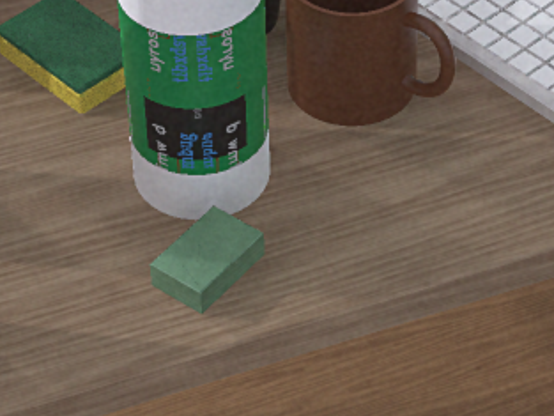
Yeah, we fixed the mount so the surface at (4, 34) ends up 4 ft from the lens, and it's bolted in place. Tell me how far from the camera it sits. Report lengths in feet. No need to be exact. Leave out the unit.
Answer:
4
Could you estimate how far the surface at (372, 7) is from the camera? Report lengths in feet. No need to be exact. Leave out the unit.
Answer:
4
